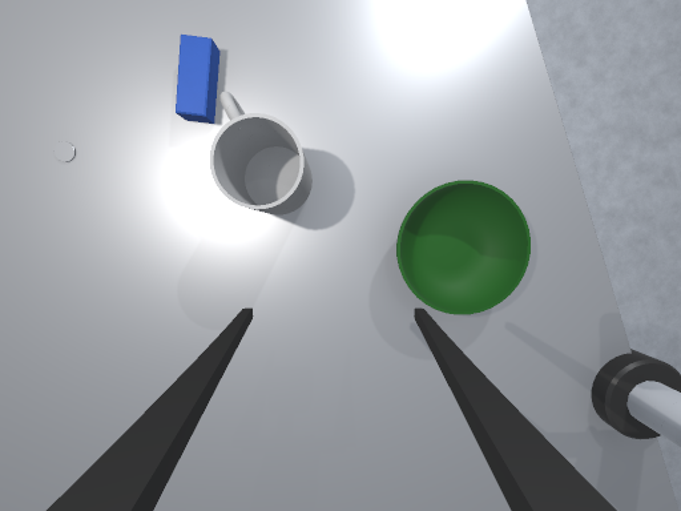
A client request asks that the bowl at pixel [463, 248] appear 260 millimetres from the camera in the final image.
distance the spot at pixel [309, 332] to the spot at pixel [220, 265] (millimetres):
119
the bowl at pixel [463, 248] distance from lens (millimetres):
316
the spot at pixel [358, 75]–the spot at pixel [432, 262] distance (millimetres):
208
